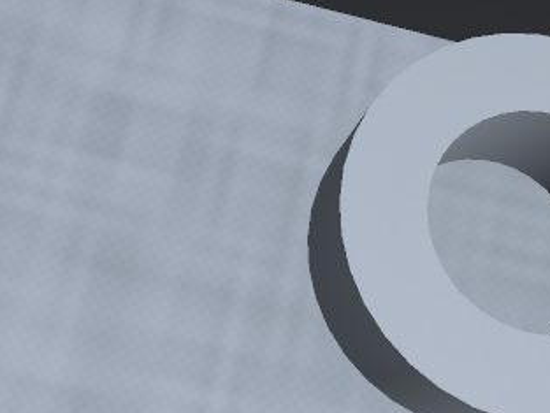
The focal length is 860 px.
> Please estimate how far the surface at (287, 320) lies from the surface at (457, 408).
The distance from the surface at (287, 320) to the surface at (457, 408) is 0.028m.
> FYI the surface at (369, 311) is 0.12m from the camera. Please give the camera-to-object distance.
The camera sees the surface at (369, 311) at a depth of 0.12m.
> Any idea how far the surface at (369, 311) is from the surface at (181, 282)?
Taking depth into account, the surface at (369, 311) and the surface at (181, 282) are 0.033m apart.
